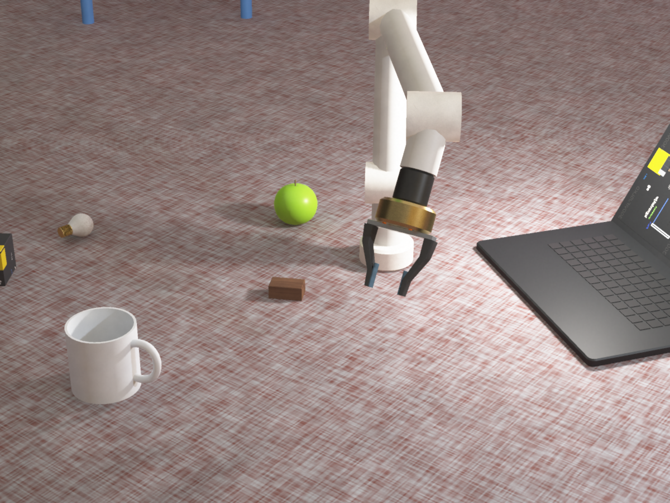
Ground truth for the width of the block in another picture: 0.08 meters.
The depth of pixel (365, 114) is 2.32 meters.
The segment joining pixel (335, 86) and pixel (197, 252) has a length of 0.78 meters.
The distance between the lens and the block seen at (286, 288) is 1.67 meters.
